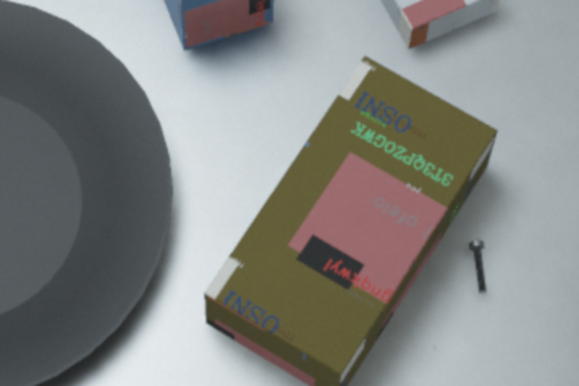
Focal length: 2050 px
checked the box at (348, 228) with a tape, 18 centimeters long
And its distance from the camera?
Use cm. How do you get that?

True span ≈ 18.0 cm (your figure)
Opposite edges: (263, 358), (432, 93)
Span in pixels = √((432 − 263)² + (358 − 93)²) = 314 px
Depth = focal length × true span / span in pixels = 2050 × 18.0 / 314 = 117.5 cm
